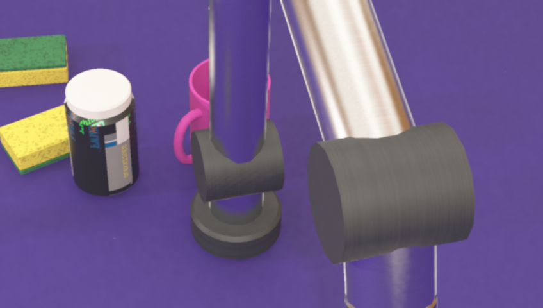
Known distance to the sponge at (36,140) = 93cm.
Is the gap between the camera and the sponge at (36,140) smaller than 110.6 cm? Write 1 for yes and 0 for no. 1
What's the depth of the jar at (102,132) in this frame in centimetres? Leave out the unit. 86.3
